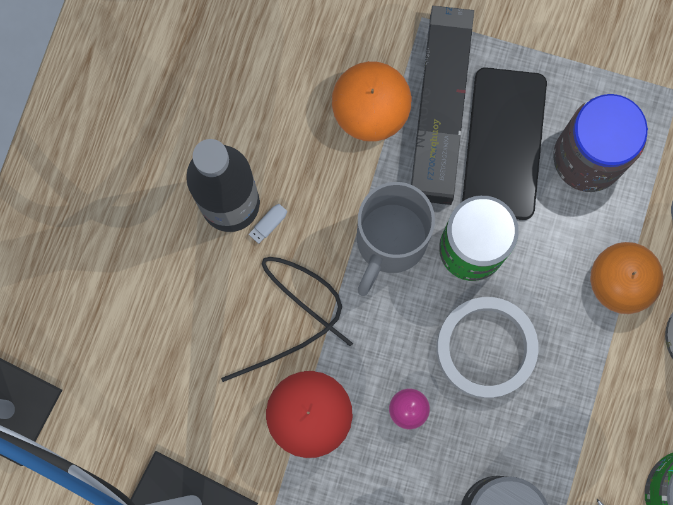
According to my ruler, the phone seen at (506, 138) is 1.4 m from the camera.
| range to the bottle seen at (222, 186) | 1.24 m |
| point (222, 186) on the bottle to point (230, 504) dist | 0.3 m |
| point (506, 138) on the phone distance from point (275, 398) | 0.33 m |
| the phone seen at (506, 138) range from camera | 1.4 m |
